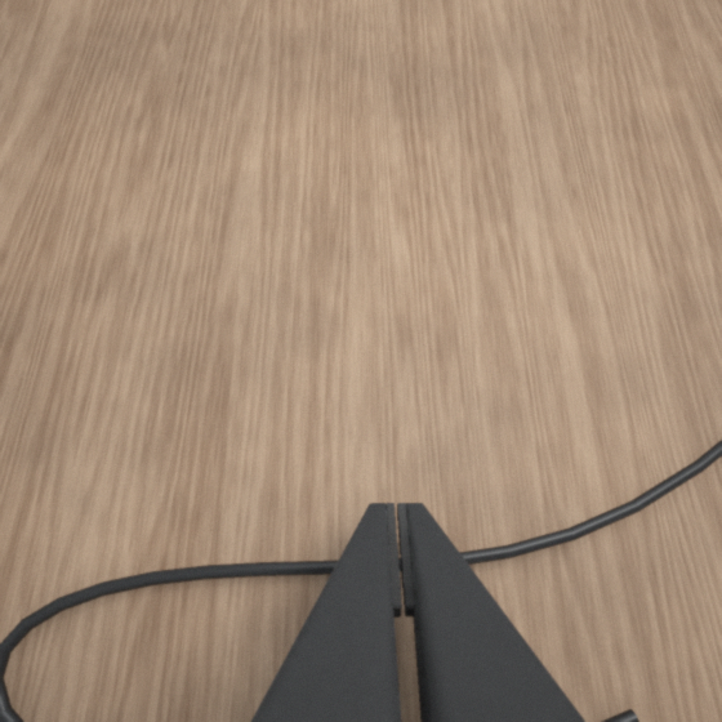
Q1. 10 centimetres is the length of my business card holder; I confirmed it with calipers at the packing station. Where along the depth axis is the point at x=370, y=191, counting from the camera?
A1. 20.8 centimetres.

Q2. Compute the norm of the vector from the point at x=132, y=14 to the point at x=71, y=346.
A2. 16.7 centimetres.

